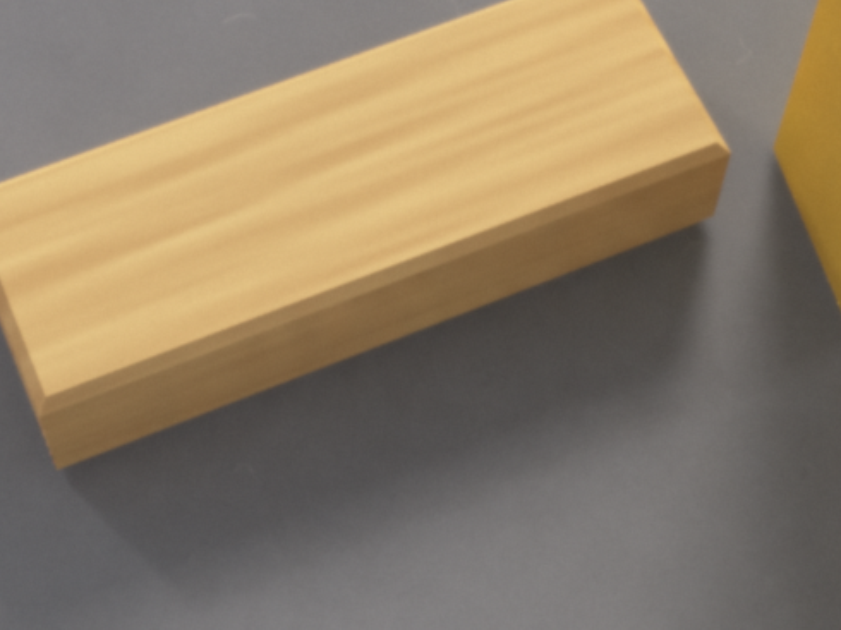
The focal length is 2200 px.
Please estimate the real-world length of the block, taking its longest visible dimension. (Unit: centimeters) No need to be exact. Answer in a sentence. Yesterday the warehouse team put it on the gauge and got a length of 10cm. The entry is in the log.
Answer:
You said it's 10cm.
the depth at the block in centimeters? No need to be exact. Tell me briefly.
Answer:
Depth: 30cm.
